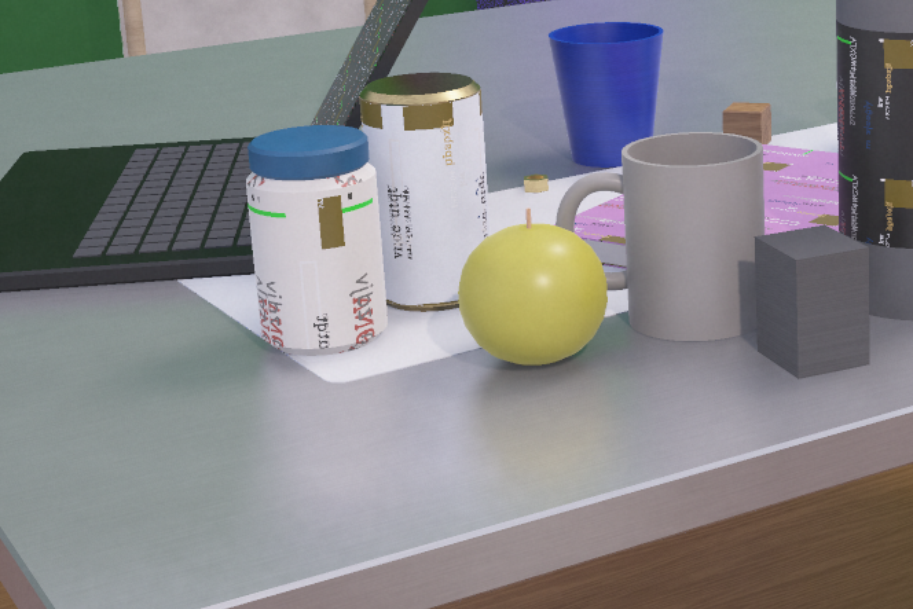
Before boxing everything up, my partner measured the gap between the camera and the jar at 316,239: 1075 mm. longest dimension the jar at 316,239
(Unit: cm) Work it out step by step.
Distance = 107.5 cm, as given
Edges: (306, 127), (325, 353)
Apparent span = sqrt((325 - 306)^2 + (353 - 127)^2) = 227 px
Focal length ≈ 1930 px
Physical span = distance * apparent span / focal length = 107.5 * 227 / 1930 = 12.6 cm
